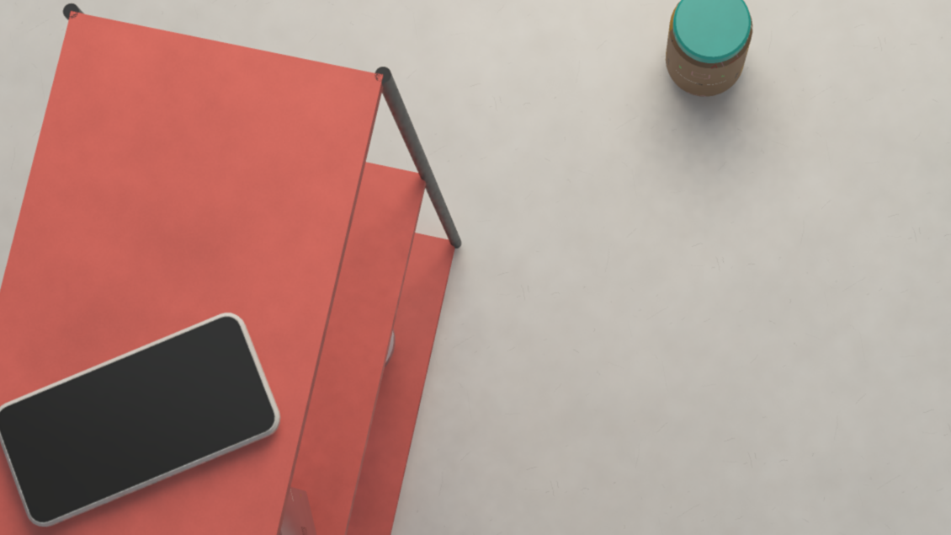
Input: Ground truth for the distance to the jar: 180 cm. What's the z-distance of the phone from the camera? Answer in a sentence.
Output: The depth is 124.9 cm.
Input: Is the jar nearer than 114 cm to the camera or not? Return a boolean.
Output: False
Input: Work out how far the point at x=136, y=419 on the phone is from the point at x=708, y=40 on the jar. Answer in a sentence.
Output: It comes to 72.5 cm.
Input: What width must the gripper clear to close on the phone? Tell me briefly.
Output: 7.4 cm wide.
